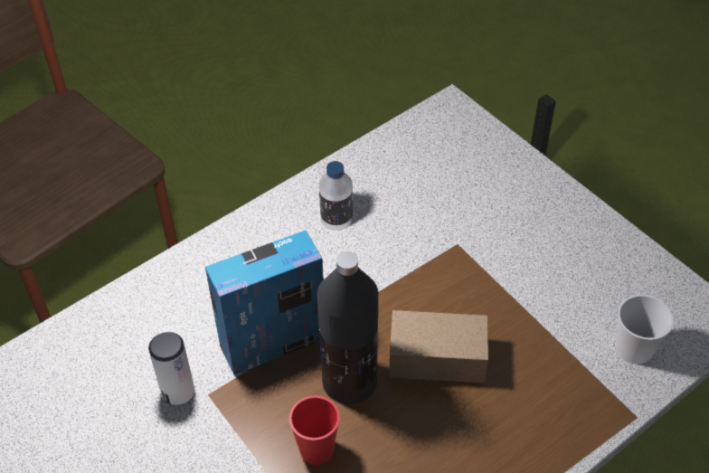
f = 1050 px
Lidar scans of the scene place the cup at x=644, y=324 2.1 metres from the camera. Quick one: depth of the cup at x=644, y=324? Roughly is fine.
2.1 metres
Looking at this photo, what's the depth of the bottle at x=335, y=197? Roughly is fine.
2.2 metres
